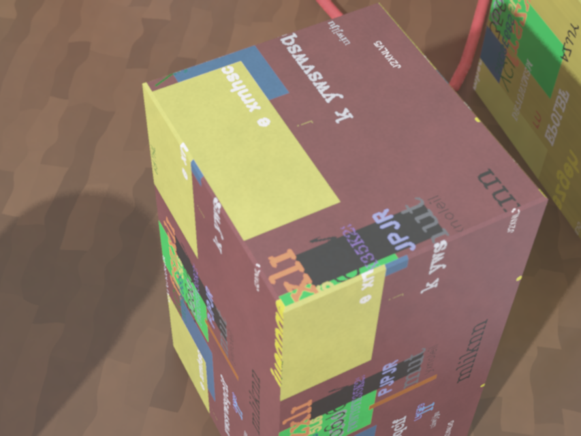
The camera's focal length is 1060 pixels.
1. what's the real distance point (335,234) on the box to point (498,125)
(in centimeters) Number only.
21.8
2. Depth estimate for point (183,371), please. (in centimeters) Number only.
36.6
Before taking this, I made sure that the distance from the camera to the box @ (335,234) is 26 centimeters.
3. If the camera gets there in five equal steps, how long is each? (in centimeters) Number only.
5.2
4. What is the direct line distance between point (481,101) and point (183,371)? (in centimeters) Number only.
19
